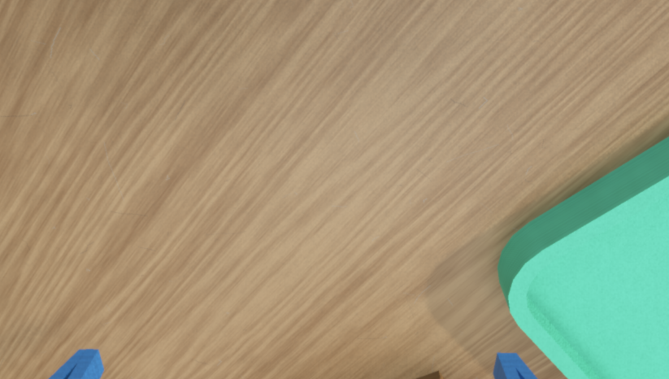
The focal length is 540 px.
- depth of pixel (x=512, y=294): 22 centimetres
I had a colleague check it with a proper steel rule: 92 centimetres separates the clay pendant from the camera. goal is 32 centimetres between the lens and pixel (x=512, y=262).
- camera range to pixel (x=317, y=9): 19 centimetres
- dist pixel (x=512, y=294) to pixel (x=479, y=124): 7 centimetres
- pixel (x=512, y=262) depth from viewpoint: 22 centimetres
